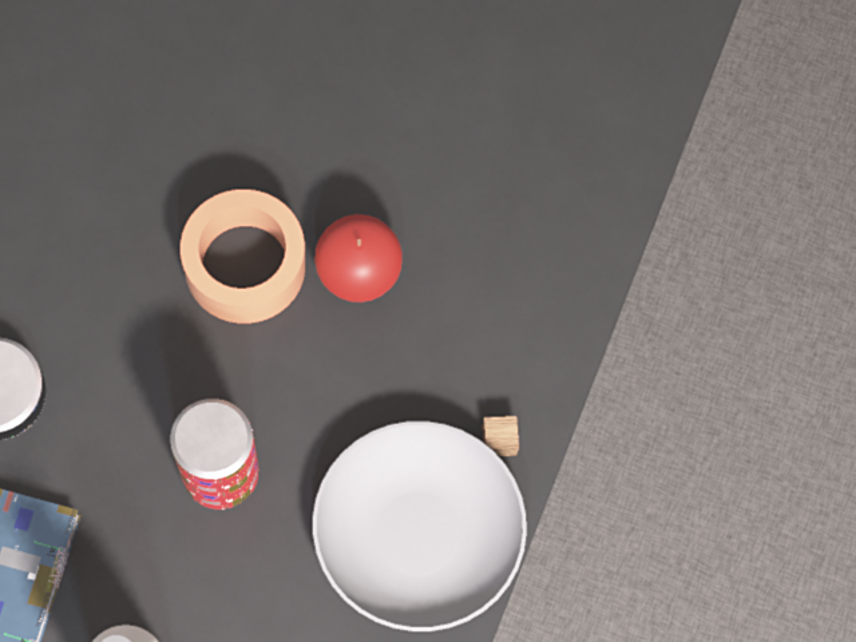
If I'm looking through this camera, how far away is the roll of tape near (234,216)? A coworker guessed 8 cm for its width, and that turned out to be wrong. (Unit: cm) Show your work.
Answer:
Physical size: about 10.5 cm
Opposite edges: (182, 256), (304, 256)
Size in the image = 304 - 182 = 122 px
Focal length: about 1970 px
Distance from the camera = focal length * physical size / size in the image = 1970 * 10.5 / 122 = 169.5 cm
